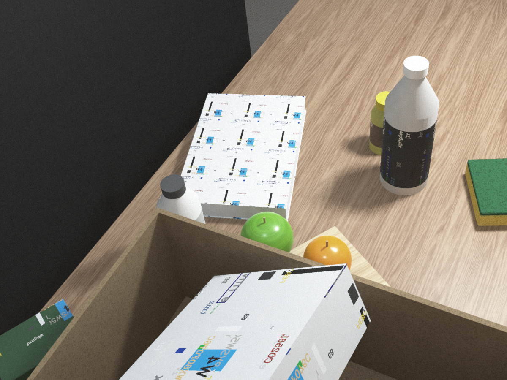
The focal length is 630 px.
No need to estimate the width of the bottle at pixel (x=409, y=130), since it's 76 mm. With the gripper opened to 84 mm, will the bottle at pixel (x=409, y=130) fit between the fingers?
yes
